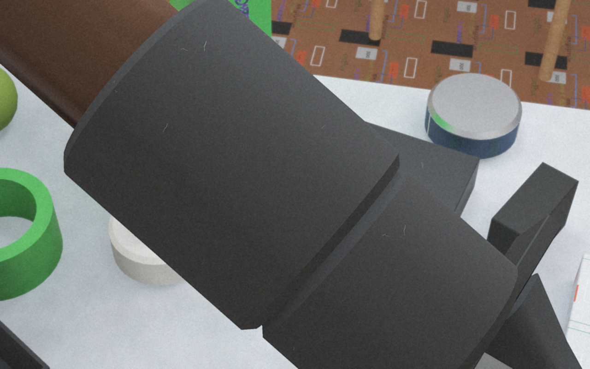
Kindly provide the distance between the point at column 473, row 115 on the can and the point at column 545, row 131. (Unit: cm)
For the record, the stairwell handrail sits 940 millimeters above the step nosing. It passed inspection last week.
8.2
